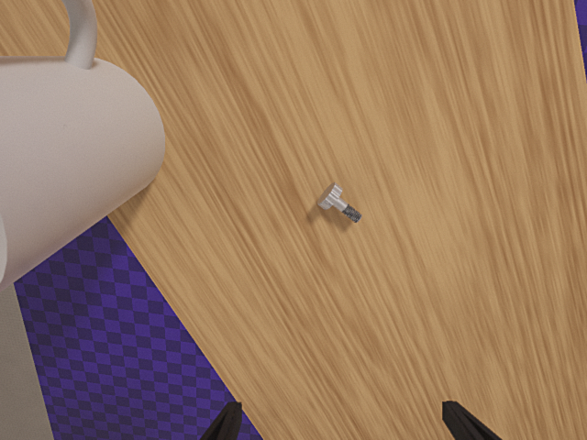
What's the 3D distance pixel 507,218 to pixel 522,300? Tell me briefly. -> Around 5.5 centimeters.
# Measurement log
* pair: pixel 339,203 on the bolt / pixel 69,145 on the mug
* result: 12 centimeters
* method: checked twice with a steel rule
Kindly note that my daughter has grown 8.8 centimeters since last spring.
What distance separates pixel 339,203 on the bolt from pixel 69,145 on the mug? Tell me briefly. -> The stated value is 12 centimeters.
